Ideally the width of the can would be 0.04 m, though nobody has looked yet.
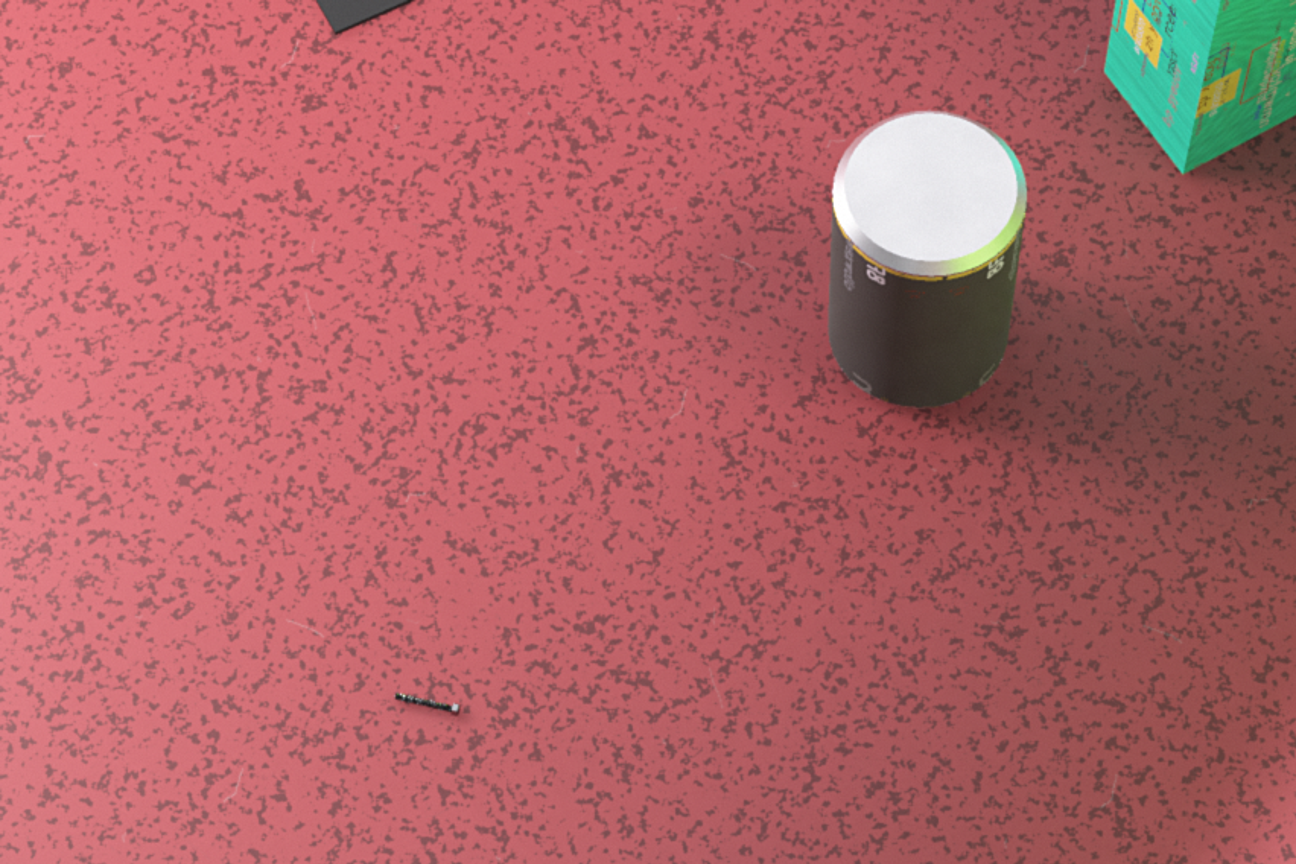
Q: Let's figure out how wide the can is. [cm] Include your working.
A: Depth ≈ 123.4 cm
Edges: (831, 256), (1018, 263)
Size in the image = sqrt((1018 - 831)^2 + (263 - 256)^2) = 187 px
Focal length ≈ 3210 px
True size = depth * size in the image / focal length = 123.4 * 187 / 3210 = 7.2 cm
